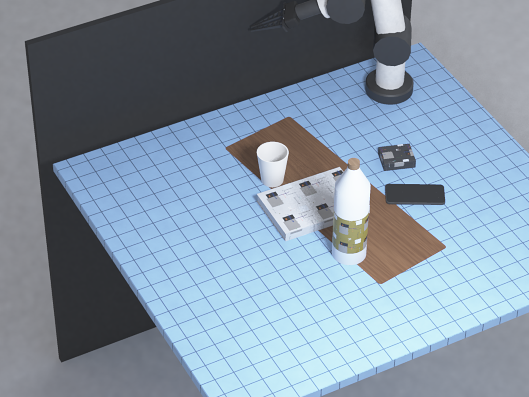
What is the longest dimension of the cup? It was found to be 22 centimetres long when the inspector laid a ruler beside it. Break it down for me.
True size ≈ 22.0 cm (from the question)
So the length is 22.0 cm.
